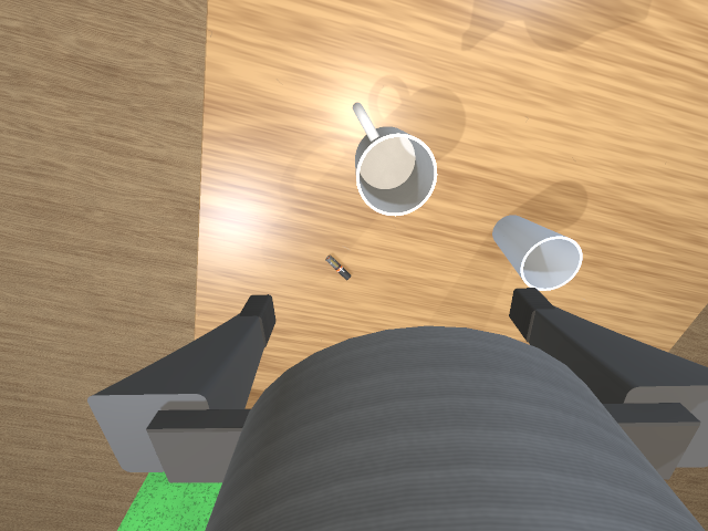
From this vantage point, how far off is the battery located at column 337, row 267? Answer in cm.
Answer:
47.7
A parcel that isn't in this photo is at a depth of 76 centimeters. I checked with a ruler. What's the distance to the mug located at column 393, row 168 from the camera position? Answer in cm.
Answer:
42.4
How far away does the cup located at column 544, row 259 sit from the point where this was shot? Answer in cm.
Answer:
41.7
